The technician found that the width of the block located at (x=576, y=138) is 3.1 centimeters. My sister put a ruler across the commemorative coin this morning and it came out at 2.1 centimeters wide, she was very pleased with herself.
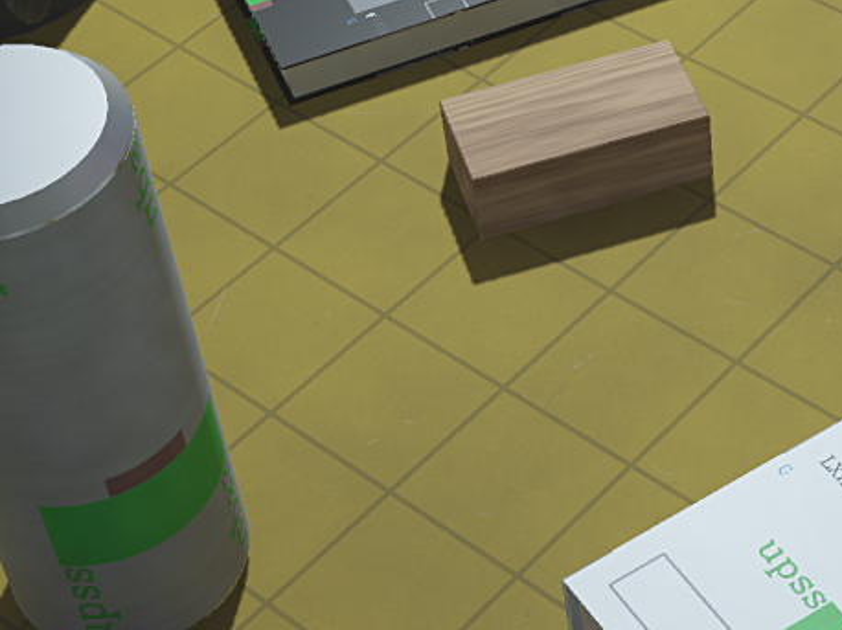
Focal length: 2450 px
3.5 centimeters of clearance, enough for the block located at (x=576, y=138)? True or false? true
